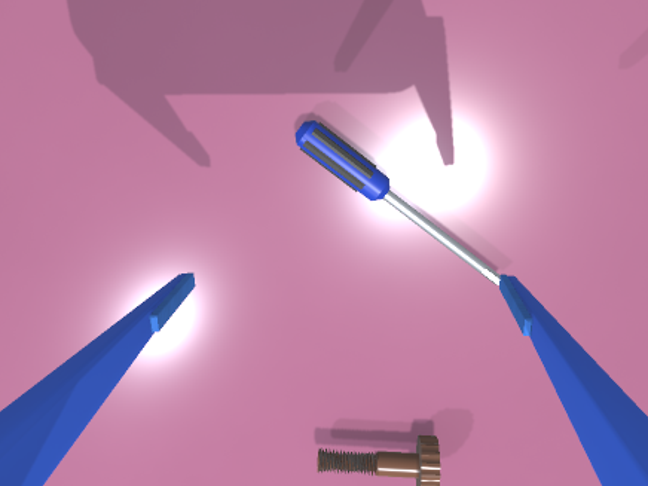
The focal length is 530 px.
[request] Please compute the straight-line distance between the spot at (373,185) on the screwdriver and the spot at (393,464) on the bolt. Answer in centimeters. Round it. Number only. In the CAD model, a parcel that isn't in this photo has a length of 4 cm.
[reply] 14
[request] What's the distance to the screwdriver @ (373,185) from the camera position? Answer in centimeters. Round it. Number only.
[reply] 21
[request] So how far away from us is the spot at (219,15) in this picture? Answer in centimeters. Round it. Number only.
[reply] 21
